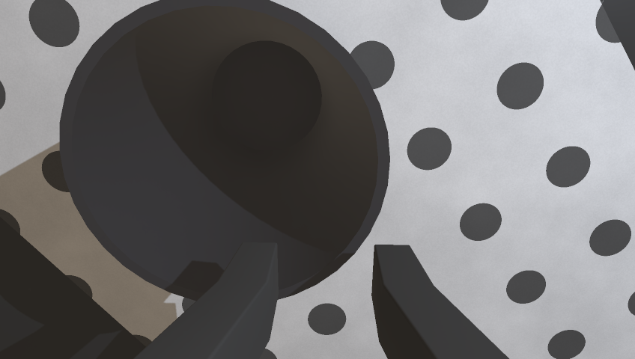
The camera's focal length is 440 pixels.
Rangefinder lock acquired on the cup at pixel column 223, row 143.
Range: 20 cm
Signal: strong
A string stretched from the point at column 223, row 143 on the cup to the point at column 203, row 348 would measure 14 cm.
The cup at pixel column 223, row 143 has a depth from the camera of 20 cm.
